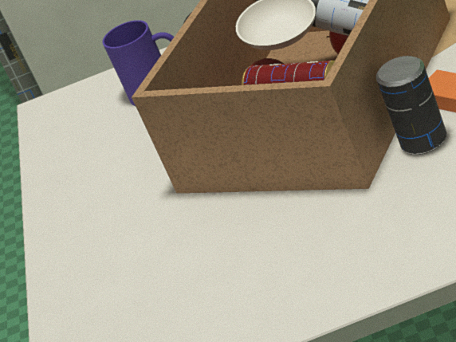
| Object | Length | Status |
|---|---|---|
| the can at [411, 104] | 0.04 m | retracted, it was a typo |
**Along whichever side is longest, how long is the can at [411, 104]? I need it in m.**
0.13 m.

